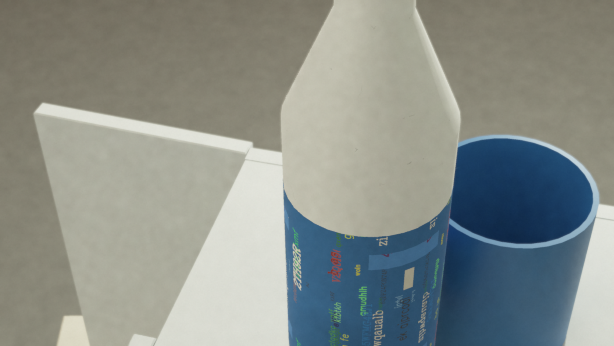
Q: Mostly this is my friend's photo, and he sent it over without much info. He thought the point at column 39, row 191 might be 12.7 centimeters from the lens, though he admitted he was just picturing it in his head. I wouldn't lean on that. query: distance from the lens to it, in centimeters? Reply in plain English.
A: About 224.1 cm.
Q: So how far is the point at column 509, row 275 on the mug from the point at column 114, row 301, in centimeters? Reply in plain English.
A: It's about 45.3 cm.
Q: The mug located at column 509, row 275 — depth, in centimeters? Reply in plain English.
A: About 48.4 cm.
